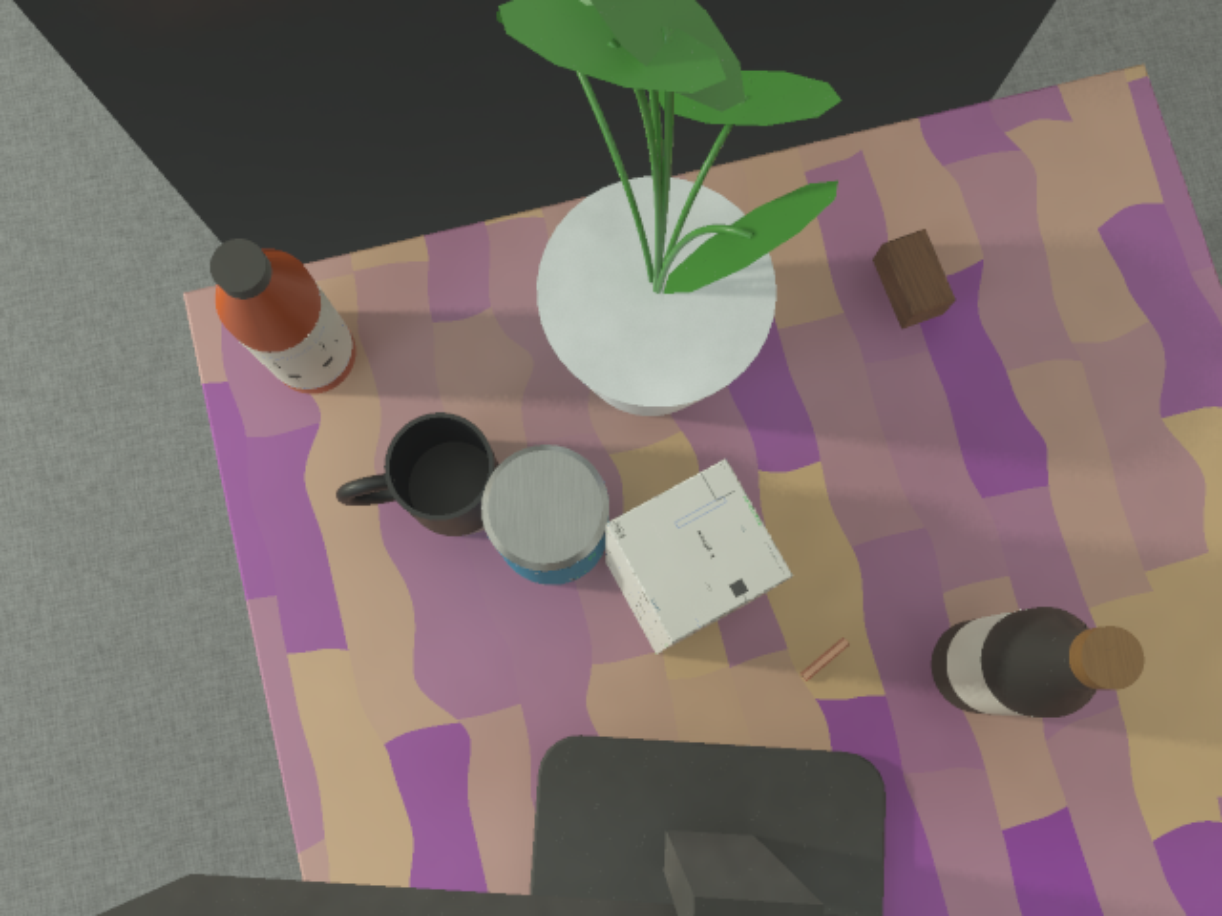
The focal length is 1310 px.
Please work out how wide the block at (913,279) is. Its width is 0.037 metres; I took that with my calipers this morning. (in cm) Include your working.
Real span ≈ 3.7 cm, as given
There's nothing to calculate: the width is 3.7 cm.
